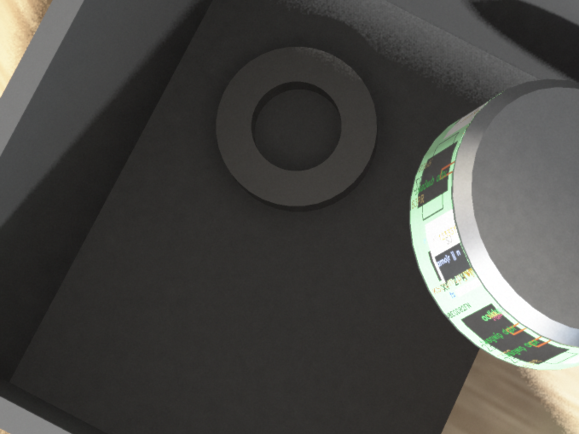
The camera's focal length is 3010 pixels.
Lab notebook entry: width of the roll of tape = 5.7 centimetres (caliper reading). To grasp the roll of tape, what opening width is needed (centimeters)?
5.7

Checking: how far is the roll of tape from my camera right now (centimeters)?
107.3

